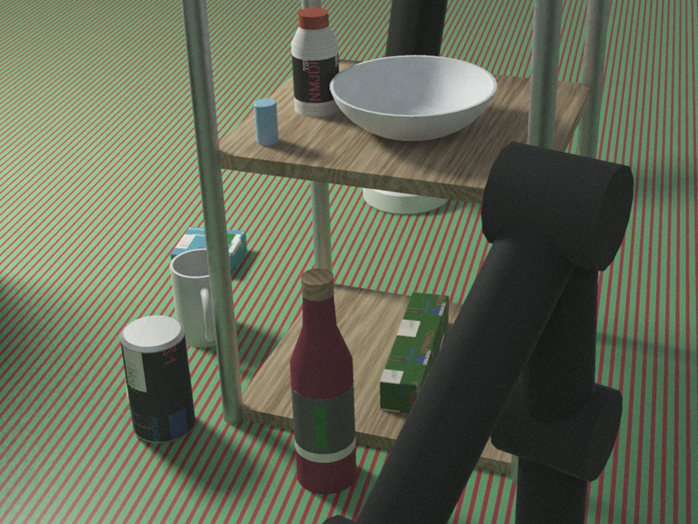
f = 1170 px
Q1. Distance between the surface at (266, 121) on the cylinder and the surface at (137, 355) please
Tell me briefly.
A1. 10.7 inches or so.

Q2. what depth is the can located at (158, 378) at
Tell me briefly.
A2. The camera is 46.5 inches from the can located at (158, 378).

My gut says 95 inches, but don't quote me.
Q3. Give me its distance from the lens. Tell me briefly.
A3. 46.5 inches.

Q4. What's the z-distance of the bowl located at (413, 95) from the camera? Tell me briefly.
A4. Estimated at 46.7 inches.

